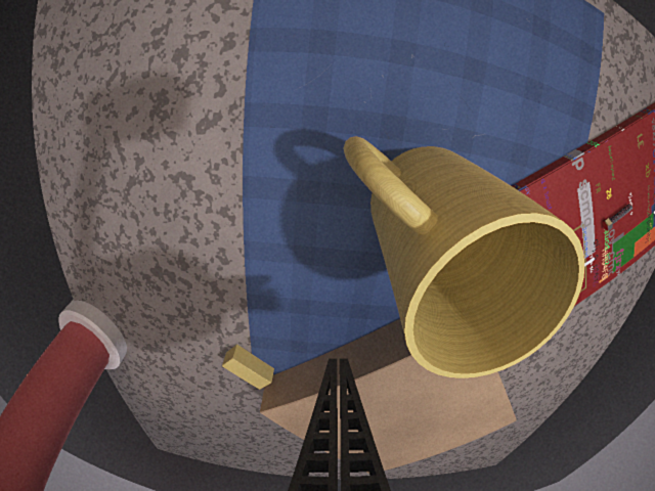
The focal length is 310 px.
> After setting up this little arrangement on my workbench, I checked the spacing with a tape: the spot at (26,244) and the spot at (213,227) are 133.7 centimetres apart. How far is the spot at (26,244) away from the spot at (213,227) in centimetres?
Straight line: 133.7 centimetres.
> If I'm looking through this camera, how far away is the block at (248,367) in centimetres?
21.9 centimetres from the camera.
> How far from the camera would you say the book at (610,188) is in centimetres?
That's 14.8 centimetres.
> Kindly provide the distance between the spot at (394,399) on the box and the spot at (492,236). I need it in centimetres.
Straight line: 13.6 centimetres.
